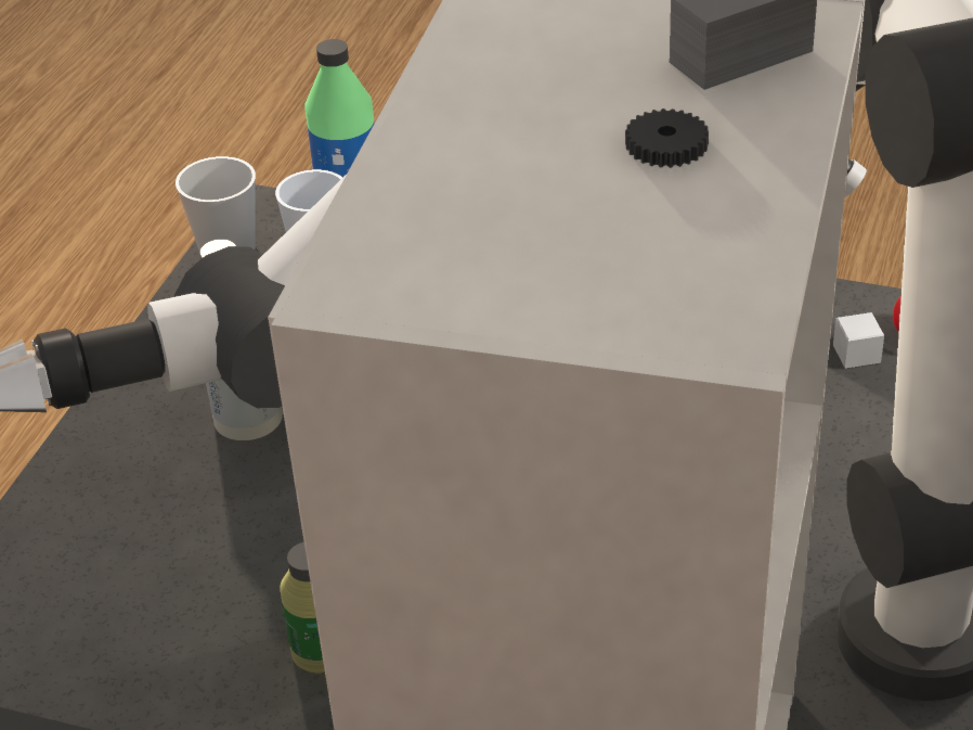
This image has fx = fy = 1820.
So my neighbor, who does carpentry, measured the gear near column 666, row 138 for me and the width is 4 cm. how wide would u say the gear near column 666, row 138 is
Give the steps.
Actual span = 4.0 cm, as given
No estimate is needed, so the answer is 4.0 cm.
